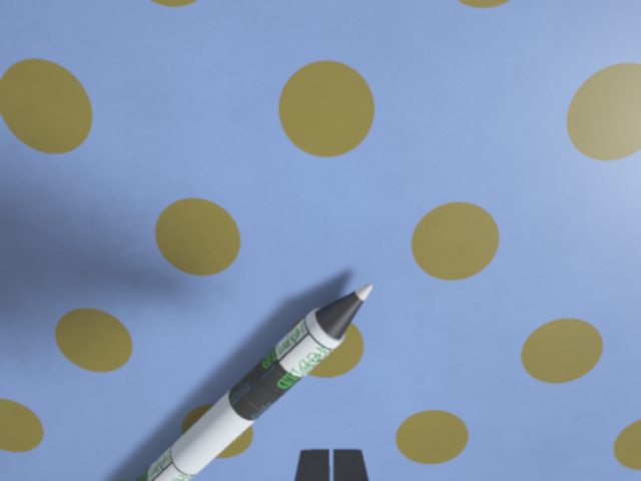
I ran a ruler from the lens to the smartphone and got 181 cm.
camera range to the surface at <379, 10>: 12 cm.
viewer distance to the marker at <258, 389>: 15 cm.
